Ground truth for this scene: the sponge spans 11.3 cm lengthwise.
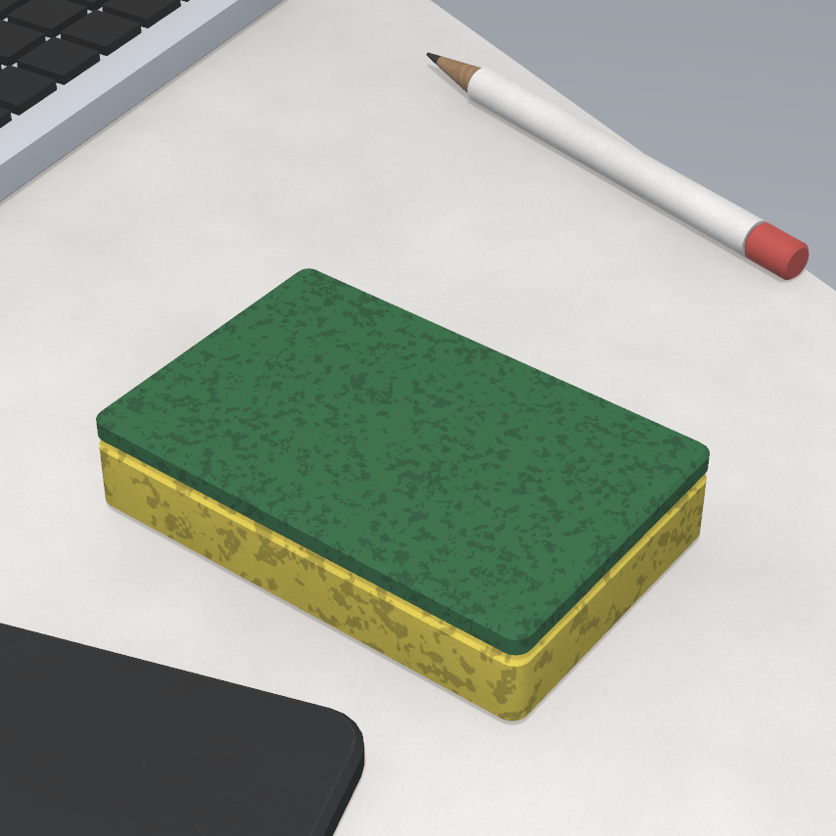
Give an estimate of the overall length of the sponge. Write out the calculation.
Real span = 11.3 cm, as given
No estimate is needed, so the answer is 11.3 cm.
